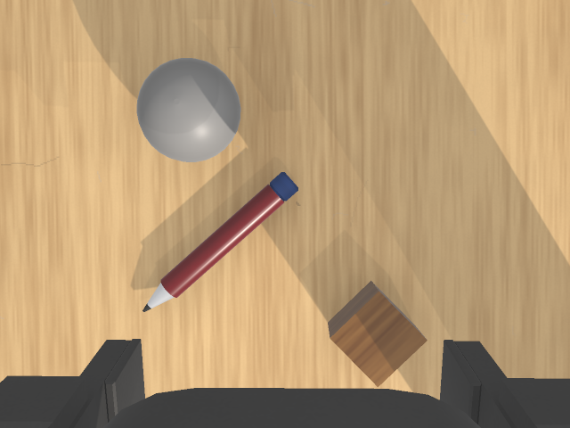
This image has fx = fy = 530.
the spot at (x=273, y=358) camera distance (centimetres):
24.5
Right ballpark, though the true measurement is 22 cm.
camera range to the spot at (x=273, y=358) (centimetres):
22
